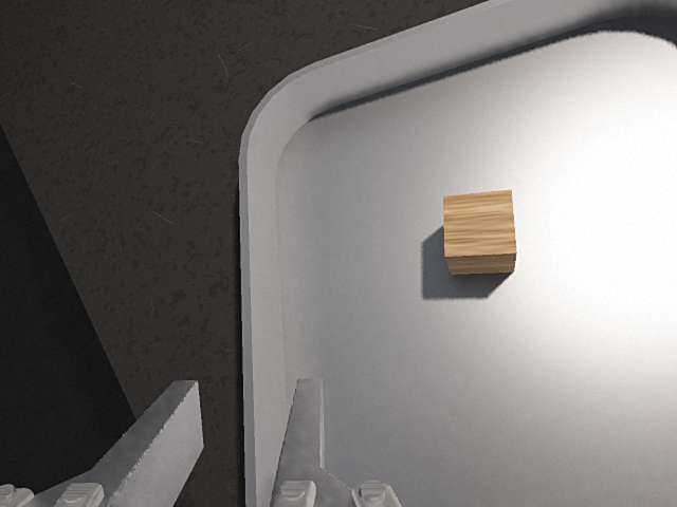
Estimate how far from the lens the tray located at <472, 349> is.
21 centimeters

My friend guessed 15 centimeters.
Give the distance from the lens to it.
21 centimeters

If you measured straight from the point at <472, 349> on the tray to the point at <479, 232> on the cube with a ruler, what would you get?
6 centimeters

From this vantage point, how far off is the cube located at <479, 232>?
19 centimeters

